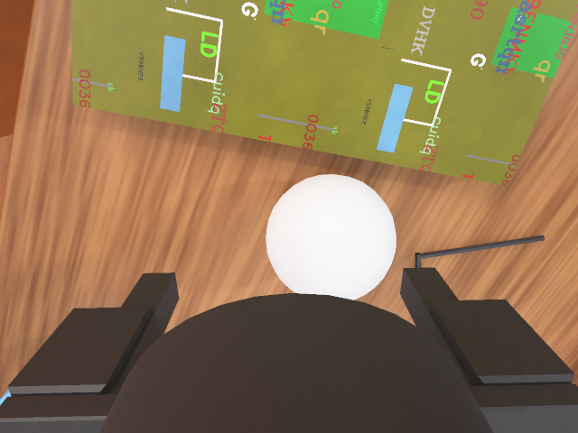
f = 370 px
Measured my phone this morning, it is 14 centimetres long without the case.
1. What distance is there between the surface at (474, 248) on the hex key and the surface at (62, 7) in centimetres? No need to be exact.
about 26 centimetres
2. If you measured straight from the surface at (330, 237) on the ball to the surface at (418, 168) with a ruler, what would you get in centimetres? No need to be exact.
about 7 centimetres
